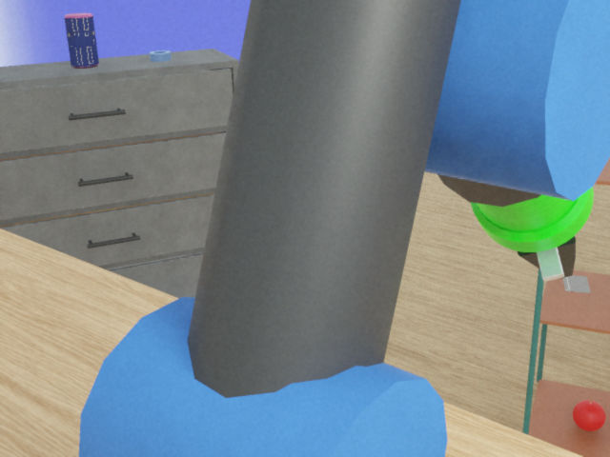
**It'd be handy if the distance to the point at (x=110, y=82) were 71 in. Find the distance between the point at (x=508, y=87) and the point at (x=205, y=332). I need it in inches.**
5.6 in

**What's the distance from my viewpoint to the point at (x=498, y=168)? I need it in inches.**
11.9 in

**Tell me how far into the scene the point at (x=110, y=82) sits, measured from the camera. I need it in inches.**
68.6 in

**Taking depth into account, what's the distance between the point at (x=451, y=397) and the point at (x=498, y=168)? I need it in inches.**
66 in

